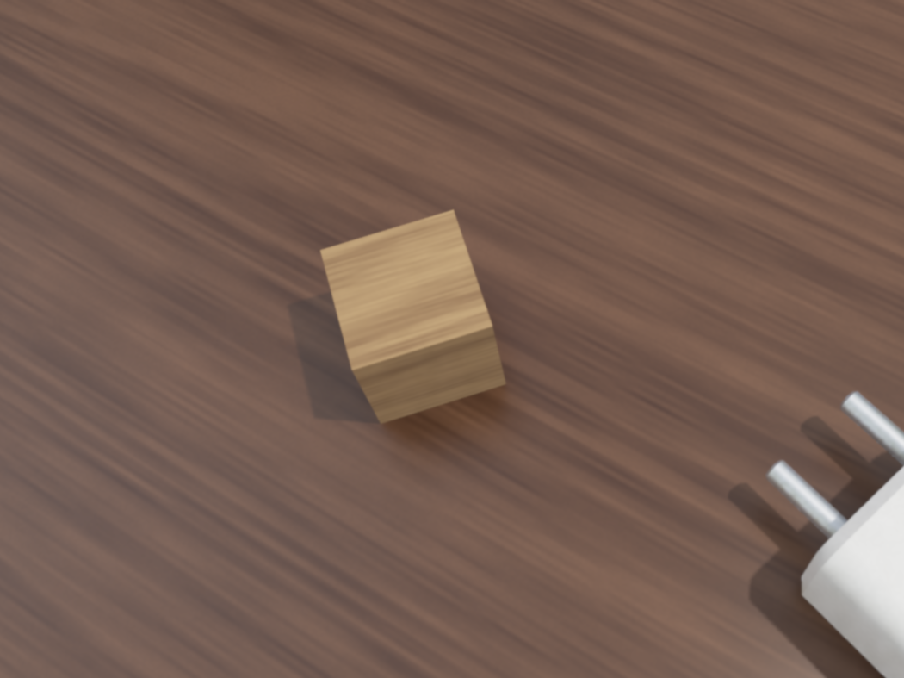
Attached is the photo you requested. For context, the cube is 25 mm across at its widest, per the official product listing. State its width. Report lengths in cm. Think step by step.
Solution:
Real size ≈ 2.5 cm (from the question)
No estimate is needed, so the answer is 2.5 cm.
